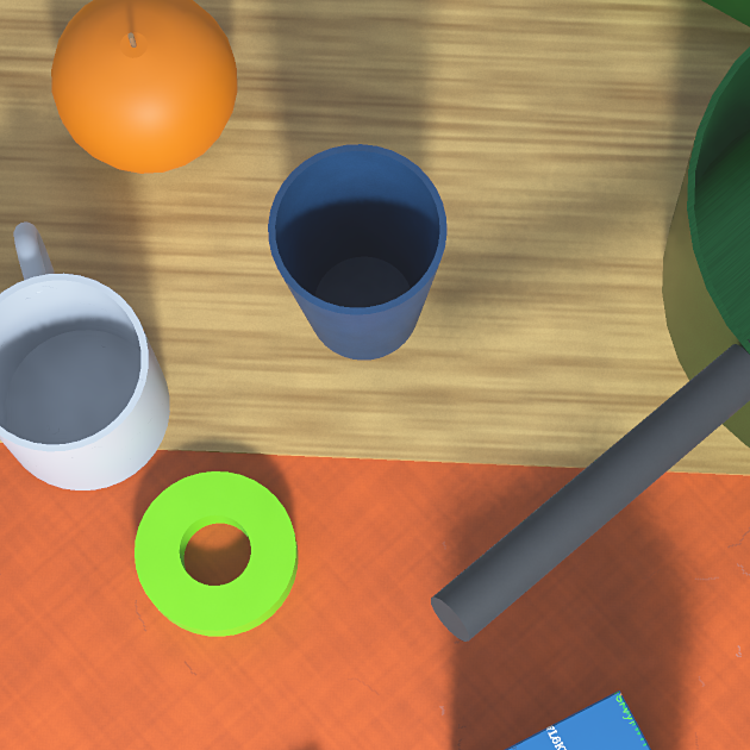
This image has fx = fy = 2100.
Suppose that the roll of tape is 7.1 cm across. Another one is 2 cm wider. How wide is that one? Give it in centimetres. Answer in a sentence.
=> That comes to 9.1 cm.
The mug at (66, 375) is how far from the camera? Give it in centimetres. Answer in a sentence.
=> The camera is 96.2 cm from the mug at (66, 375).
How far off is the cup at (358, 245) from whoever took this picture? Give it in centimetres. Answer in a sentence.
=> The camera is 96.2 cm from the cup at (358, 245).
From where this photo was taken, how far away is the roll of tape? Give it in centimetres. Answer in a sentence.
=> It's 93.5 cm away.
